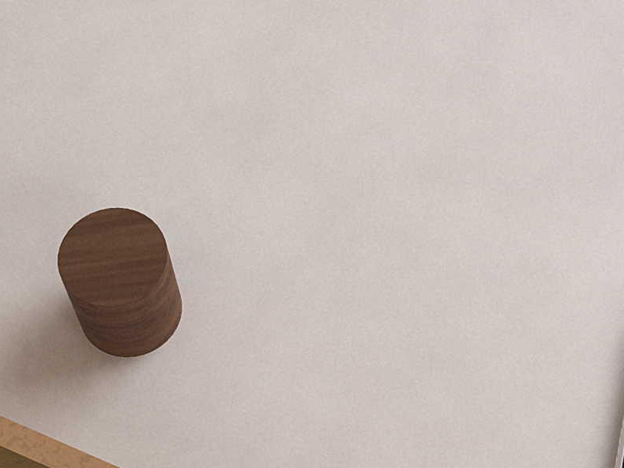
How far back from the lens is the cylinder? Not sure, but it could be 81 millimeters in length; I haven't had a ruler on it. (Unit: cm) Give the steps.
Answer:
True size: about 5.8 cm
Edge pixels: (94, 212), (150, 352)
Apparent size = sqrt((150 - 94)^2 + (352 - 212)^2) = 151 px
Focal length: about 1600 px
Depth = focal length * true size / apparent size = 1600 * 5.8 / 151 = 61.5 cm
